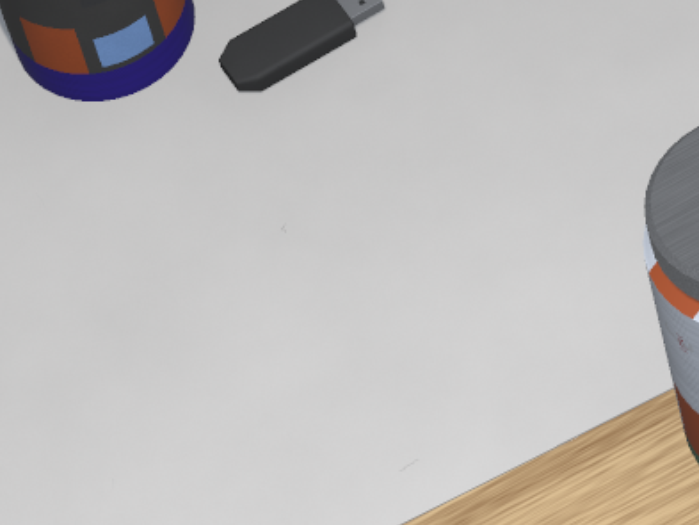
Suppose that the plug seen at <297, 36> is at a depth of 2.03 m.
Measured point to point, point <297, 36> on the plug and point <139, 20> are 0.05 m apart.
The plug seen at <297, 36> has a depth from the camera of 2.03 m.
